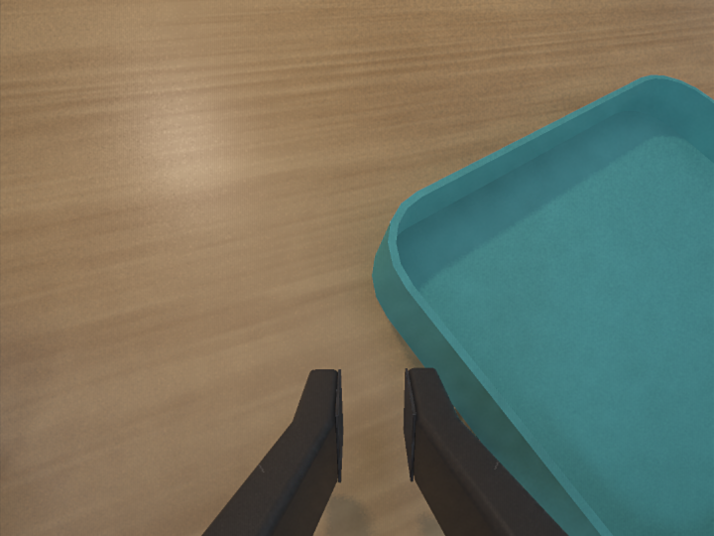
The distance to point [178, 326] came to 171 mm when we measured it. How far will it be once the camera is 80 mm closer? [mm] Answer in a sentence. That would be 91 mm.
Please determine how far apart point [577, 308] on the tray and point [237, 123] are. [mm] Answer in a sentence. It comes to 198 mm.
